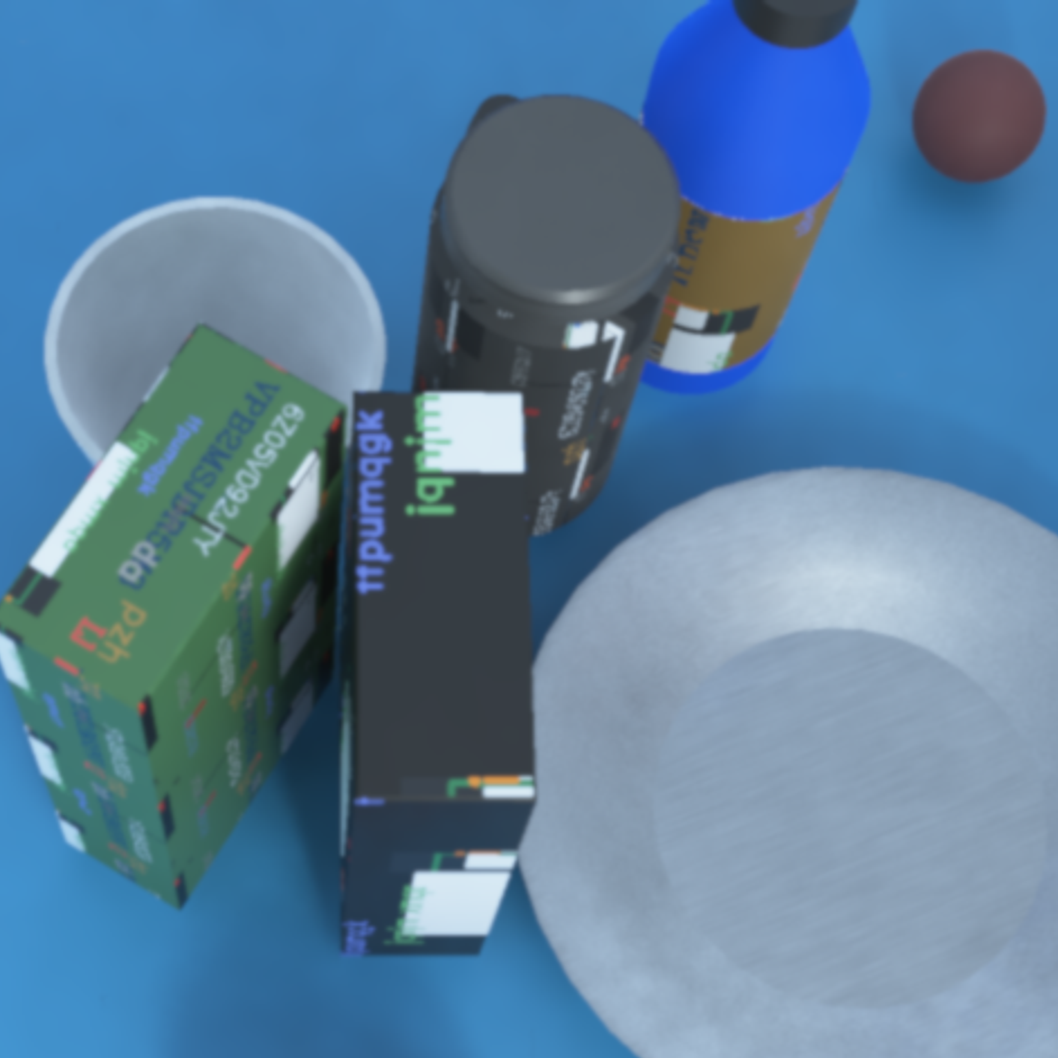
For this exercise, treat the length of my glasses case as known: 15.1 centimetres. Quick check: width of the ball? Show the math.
Distance from the camera ≈ 69.3 cm
Endpoints: (913, 116), (1045, 116)
Span in pixels = 1045 - 913 = 132 px
Focal length ≈ 2300 px
Physical span = distance from the camera * span in pixels / focal length = 69.3 * 132 / 2300 = 4.0 cm
